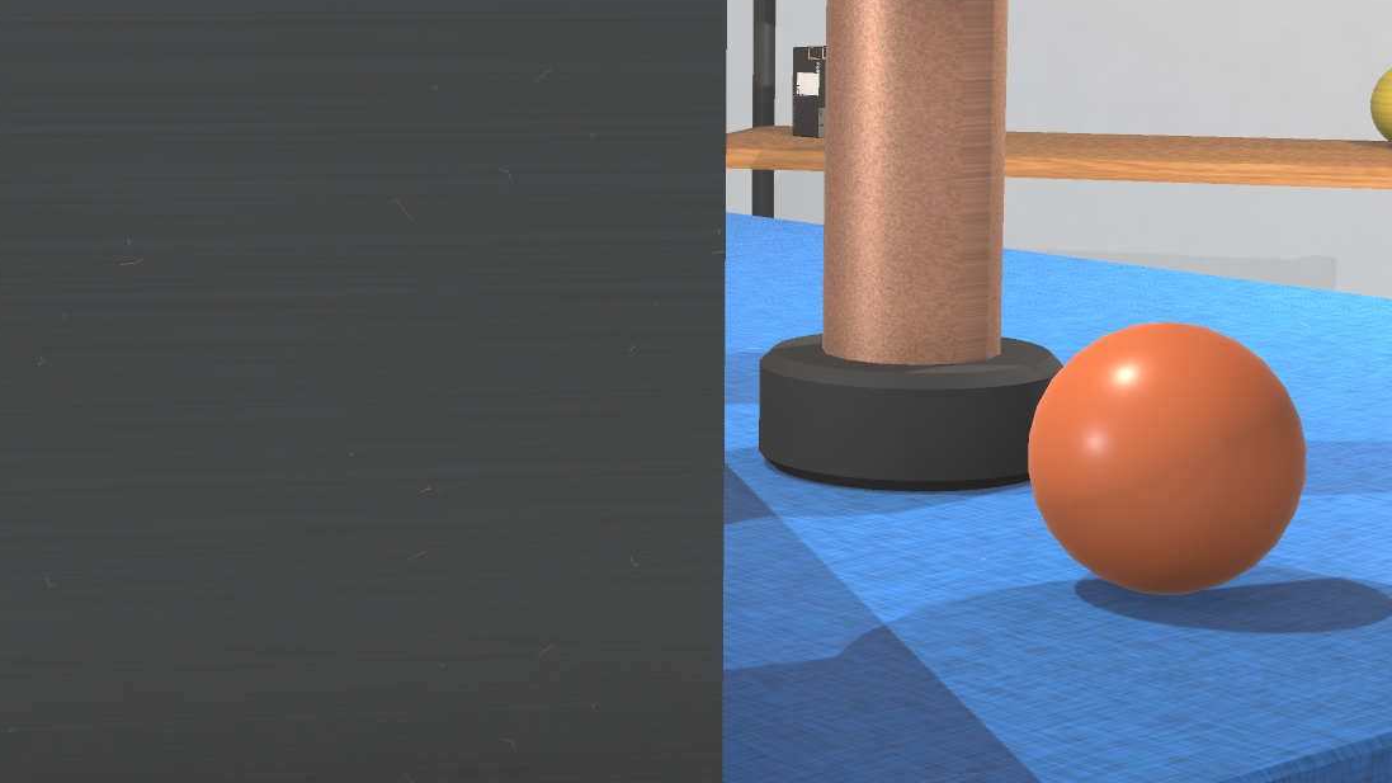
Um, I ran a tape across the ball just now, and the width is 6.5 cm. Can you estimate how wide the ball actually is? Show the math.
Actual size ≈ 6.5 cm (given)
So the width is 6.5 cm.
